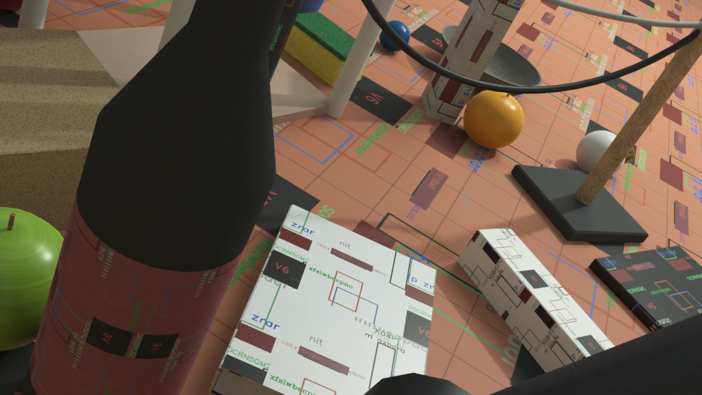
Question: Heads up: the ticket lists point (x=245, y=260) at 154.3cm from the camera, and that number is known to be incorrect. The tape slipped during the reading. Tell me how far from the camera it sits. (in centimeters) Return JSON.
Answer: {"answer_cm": 56.9}

